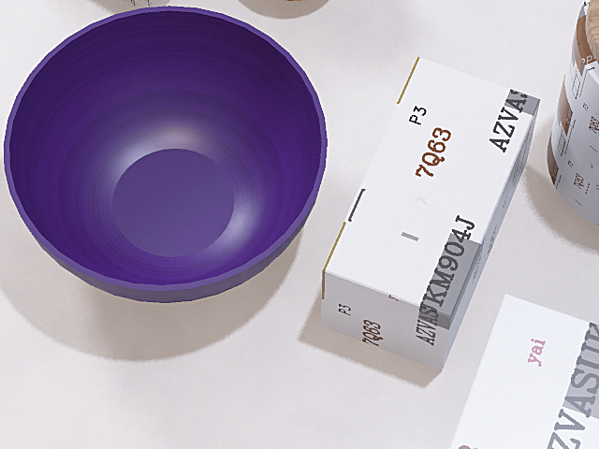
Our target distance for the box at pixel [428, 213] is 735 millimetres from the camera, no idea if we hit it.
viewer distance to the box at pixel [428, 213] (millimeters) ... 956
